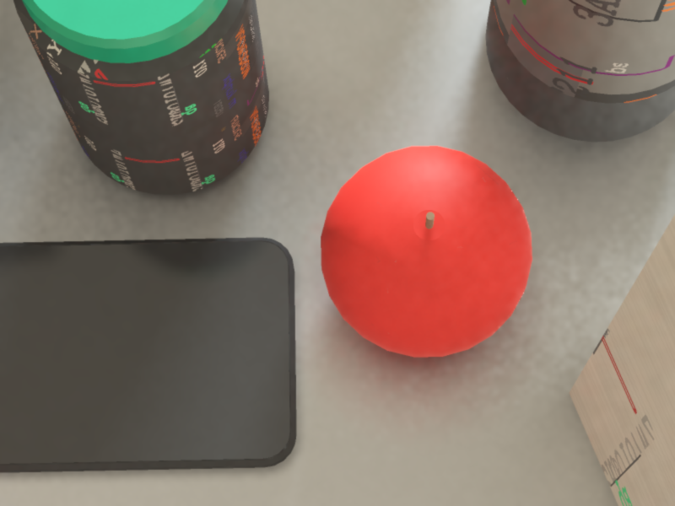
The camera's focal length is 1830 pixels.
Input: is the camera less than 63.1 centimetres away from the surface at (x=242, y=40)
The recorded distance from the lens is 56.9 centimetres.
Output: Yes
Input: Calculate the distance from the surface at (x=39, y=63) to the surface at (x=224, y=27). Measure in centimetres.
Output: 15.2
